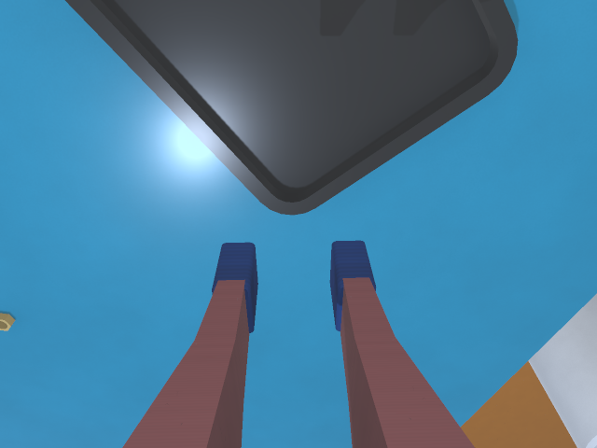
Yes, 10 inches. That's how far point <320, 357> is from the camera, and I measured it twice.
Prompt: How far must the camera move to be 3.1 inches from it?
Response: It works out to 6.9 inches.

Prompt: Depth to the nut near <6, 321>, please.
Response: Depth: 8.9 inches.

